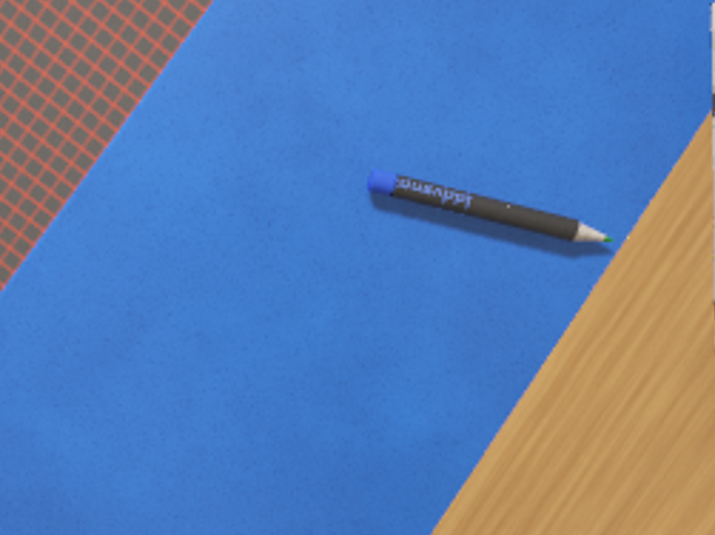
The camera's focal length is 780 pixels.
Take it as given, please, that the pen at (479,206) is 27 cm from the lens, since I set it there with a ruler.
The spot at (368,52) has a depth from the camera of 26.9 cm.
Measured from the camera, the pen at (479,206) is 27 cm away.
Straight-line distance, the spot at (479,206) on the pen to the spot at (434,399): 7 cm.
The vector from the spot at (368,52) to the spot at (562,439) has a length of 15.1 cm.
